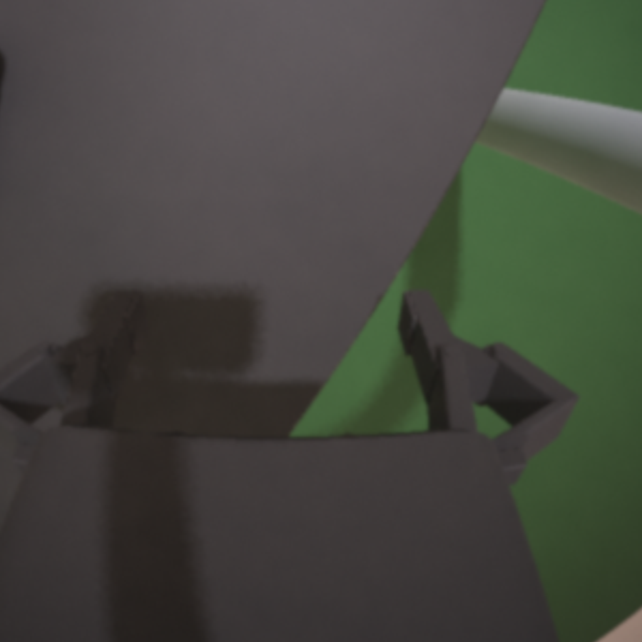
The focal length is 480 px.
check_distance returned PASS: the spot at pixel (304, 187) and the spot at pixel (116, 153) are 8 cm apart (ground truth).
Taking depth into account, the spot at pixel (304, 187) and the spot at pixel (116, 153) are 8 cm apart.
